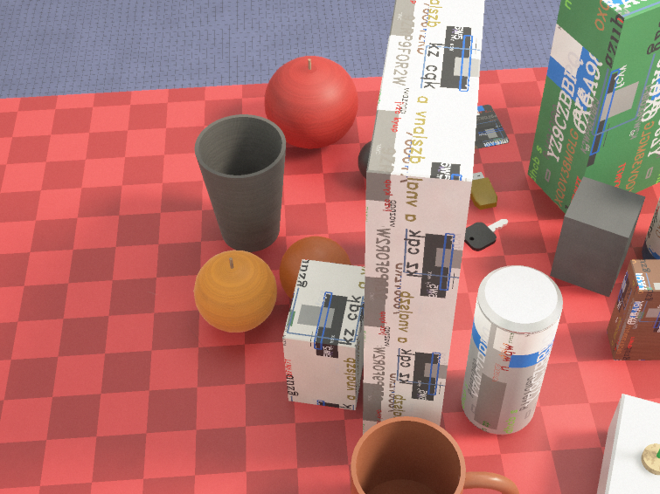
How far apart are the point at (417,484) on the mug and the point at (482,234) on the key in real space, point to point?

23.6 centimetres

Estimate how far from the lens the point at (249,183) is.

73.6 centimetres

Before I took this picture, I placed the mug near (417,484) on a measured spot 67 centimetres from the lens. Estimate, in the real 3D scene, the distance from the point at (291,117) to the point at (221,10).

157.7 centimetres

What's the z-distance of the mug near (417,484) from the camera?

67 centimetres

